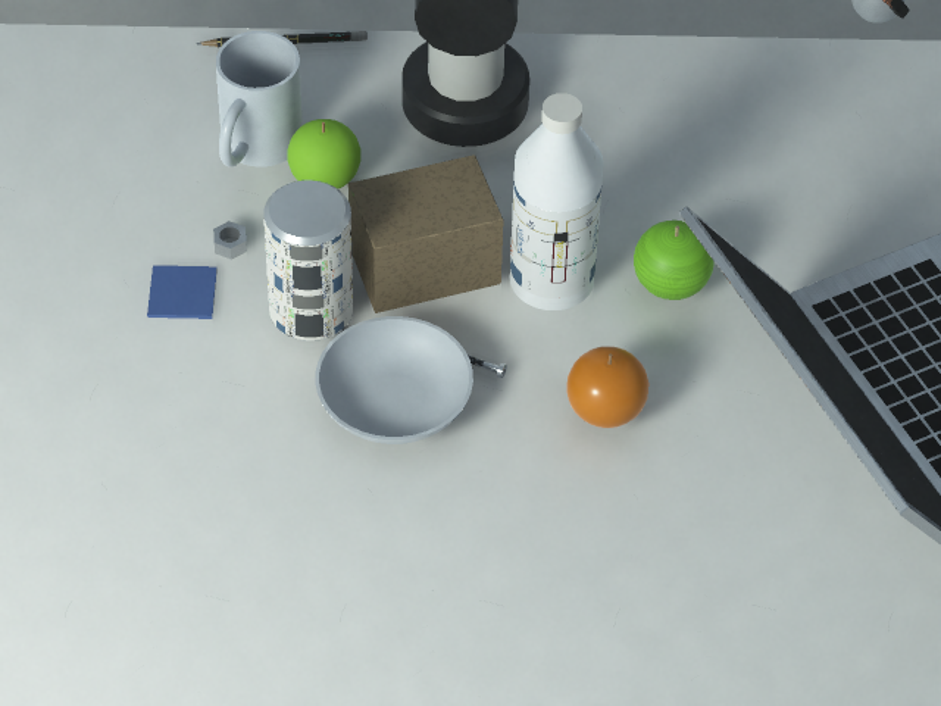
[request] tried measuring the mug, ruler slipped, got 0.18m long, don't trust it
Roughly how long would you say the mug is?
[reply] 0.11m
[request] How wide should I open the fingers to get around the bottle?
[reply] 0.07m
